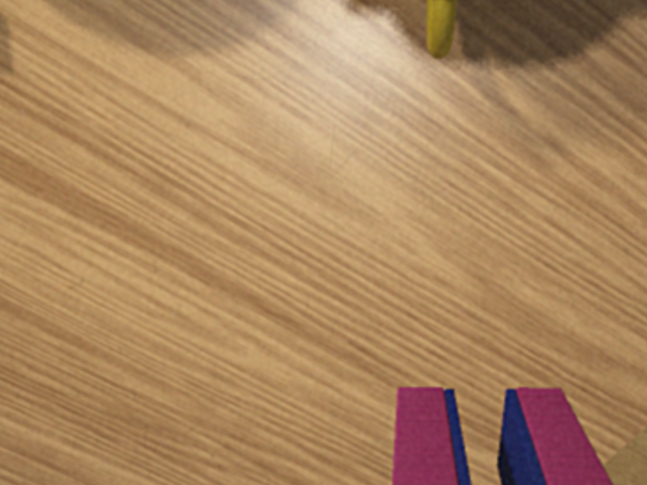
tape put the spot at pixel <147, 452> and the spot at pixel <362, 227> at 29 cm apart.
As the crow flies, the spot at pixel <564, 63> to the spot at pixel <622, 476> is 167.4 cm.
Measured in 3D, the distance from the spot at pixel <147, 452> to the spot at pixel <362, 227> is 29 cm.
